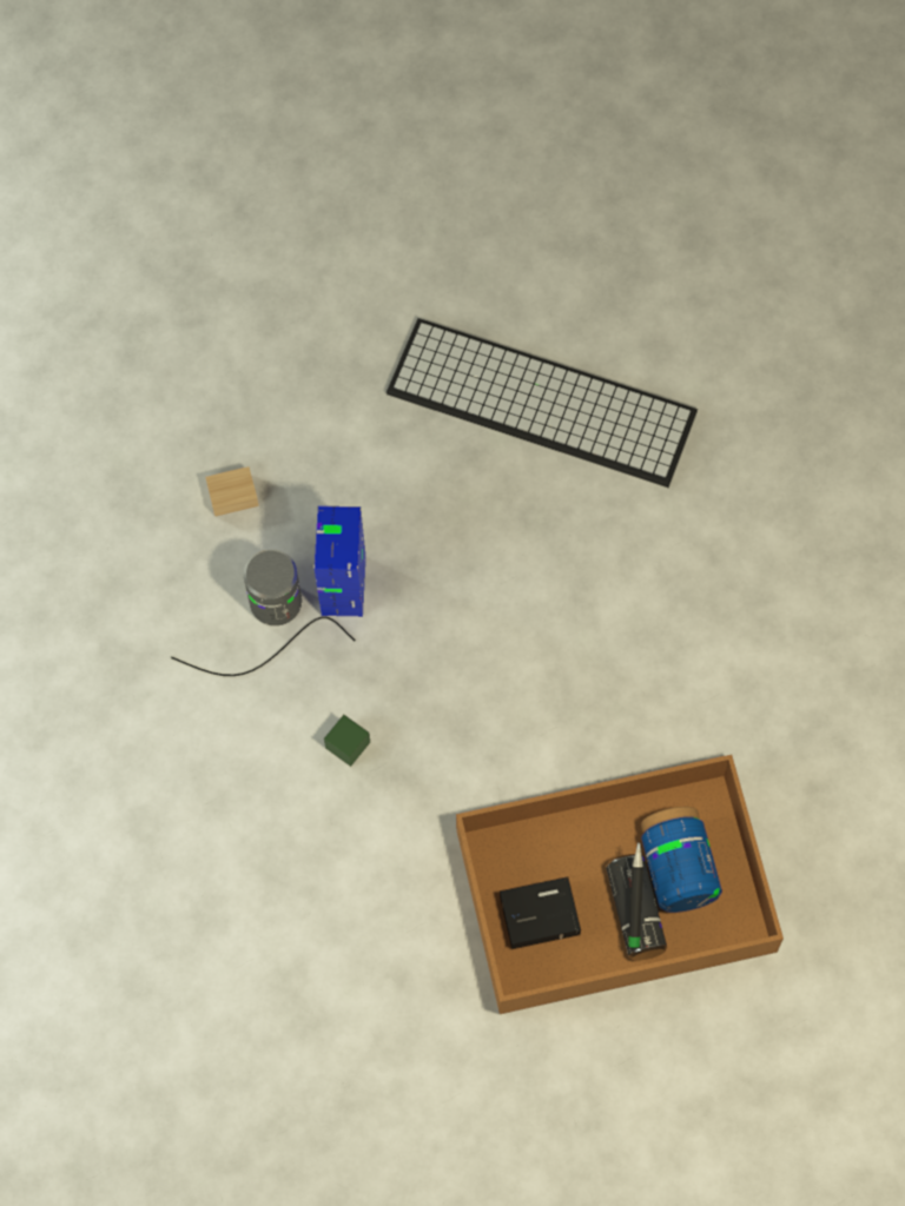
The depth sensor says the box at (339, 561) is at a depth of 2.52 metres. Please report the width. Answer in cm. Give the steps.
Depth = 252.0 cm (as stated)
Edge pixels: (314, 560), (364, 562)
Size in the image = sqrt((364 - 314)^2 + (562 - 560)^2) = 50 px
Focal length ≈ 2520 px
True size = depth * size in the image / focal length = 252.0 * 50 / 2520 = 5.0 cm
